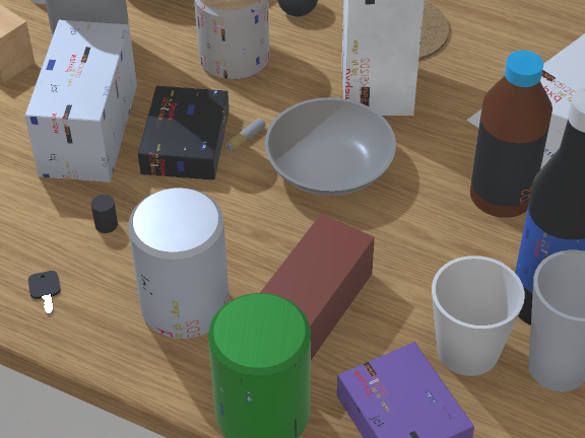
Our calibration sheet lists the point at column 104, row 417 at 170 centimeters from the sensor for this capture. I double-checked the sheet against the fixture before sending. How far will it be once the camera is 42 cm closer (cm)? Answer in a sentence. That comes to 128 cm.
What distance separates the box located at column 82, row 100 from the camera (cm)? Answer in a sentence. The camera is separated from the box located at column 82, row 100 by 93.5 cm.
